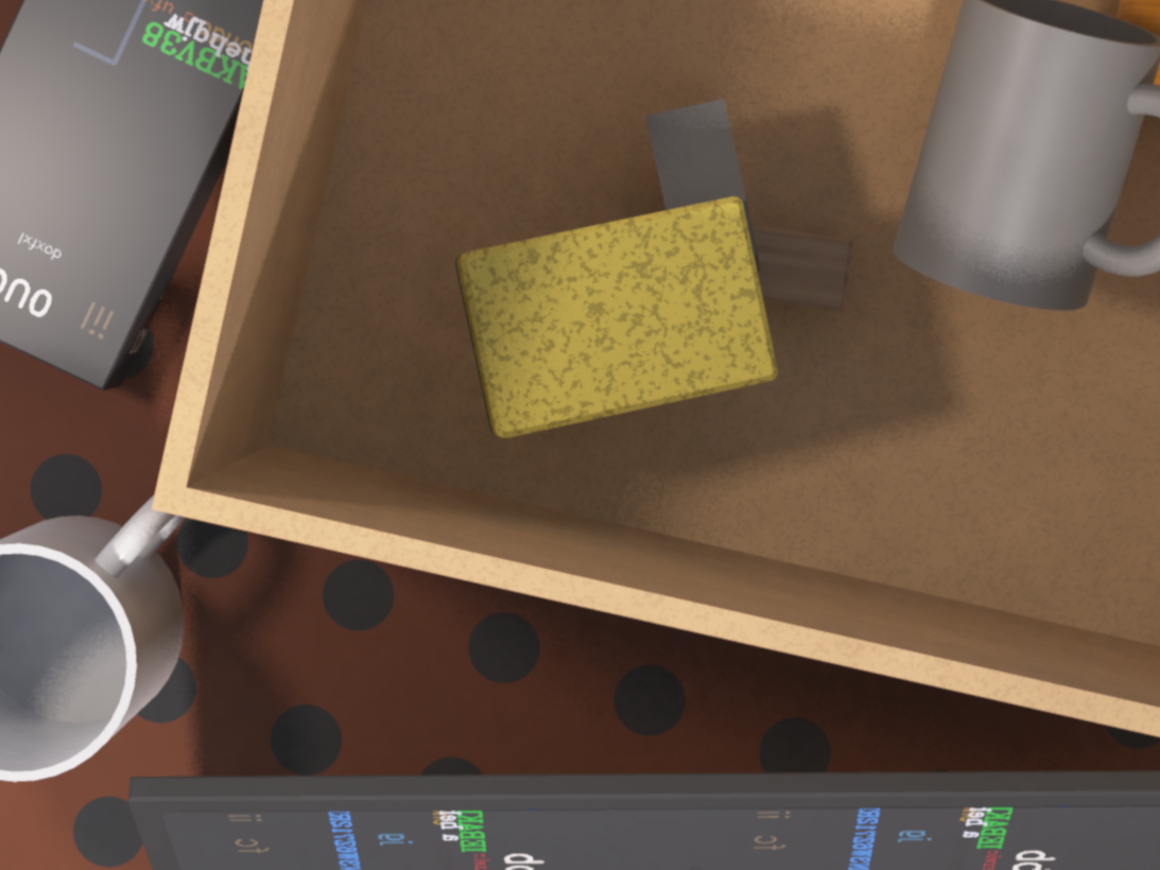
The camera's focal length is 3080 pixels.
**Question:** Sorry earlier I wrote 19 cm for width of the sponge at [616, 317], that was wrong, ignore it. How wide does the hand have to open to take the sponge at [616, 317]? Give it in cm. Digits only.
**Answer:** 6

